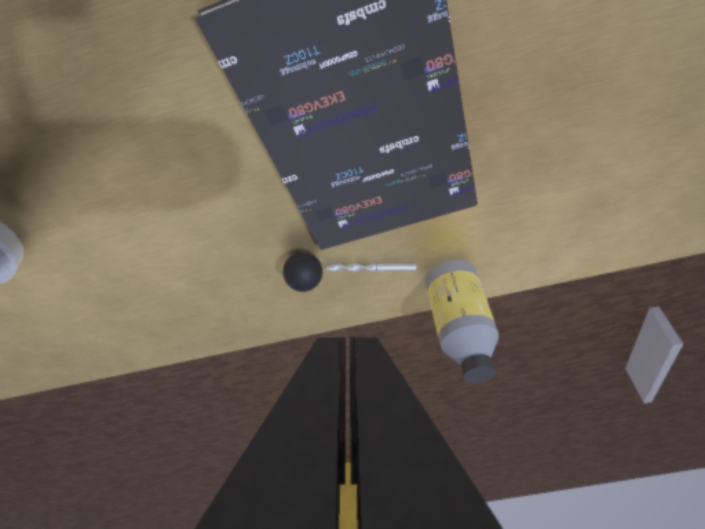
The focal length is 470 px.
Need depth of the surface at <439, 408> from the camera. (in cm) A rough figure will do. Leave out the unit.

266

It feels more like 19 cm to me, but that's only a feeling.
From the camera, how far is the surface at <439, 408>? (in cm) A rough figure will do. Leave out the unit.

266

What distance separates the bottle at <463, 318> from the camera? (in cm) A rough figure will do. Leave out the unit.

45

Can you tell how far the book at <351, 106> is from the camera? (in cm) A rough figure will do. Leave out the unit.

34

